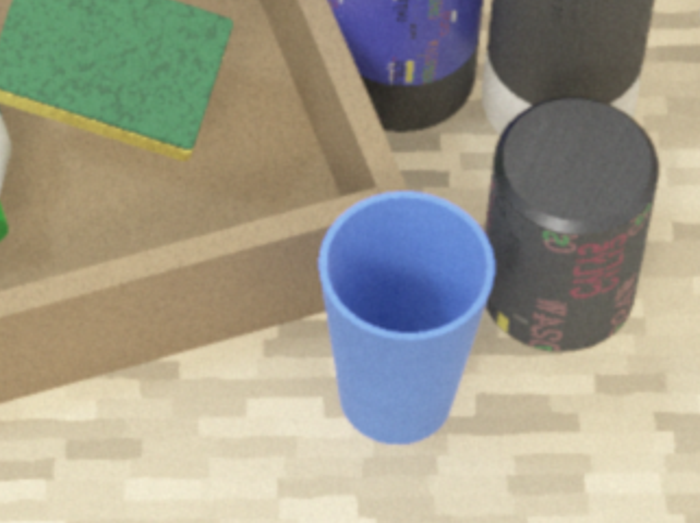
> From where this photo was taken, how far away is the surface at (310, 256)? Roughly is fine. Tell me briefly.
Roughly 1.5 m from the viewpoint.
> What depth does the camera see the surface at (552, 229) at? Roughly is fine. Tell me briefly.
Looks like 1.4 m.
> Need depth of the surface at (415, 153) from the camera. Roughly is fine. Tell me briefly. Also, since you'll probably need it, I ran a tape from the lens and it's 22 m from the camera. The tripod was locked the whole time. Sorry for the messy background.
It looks closer to 1.6 m, so I'd double-check that 22 m.
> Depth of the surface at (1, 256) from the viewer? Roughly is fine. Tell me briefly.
1.5 m, roughly.
